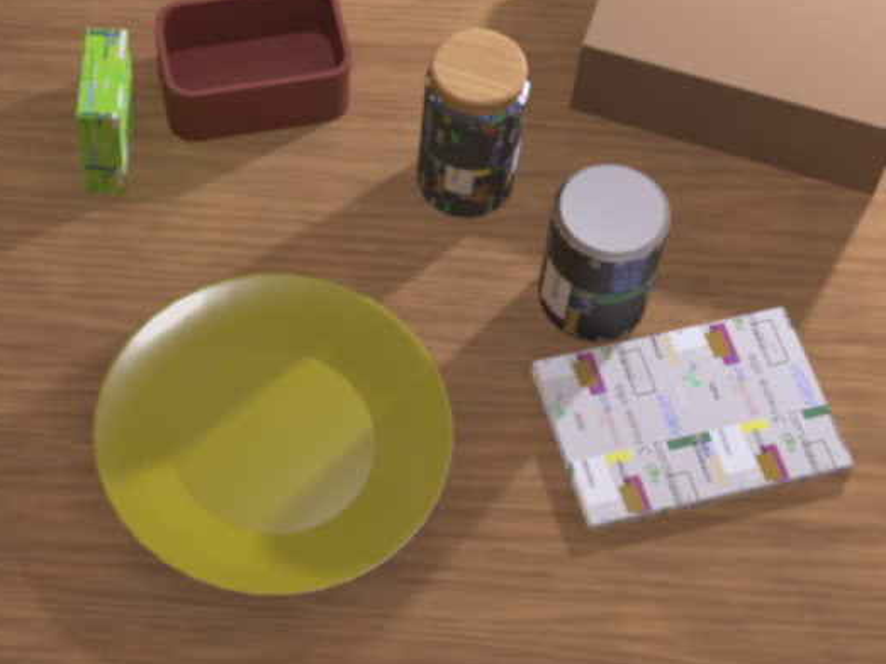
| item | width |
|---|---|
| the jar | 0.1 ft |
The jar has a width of 0.1 ft.
